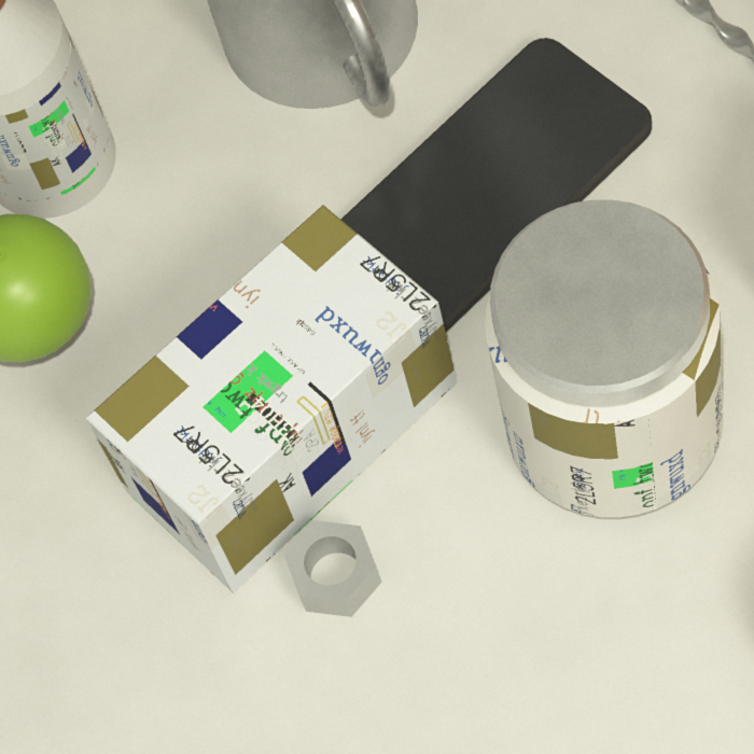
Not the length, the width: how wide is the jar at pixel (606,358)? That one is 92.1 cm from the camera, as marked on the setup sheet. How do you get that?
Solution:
Depth = 92.1 cm, as given
Opposite edges: (493, 374), (720, 342)
Size in the image = √((720 - 493)² + (374 - 342)²) = 229 px
Focal length ≈ 2510 px
Physical size = depth · size in the image / focal length = 92.1 · 229 / 2510 = 8.4 cm
